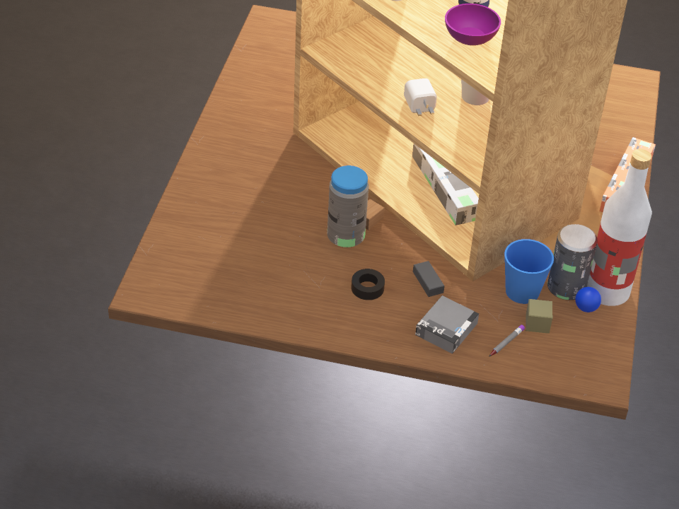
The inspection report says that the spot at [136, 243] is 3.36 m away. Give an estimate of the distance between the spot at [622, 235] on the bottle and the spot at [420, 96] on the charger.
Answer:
0.41 m
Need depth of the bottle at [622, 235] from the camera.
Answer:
2.24 m
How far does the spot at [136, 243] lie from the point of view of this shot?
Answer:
3.36 m
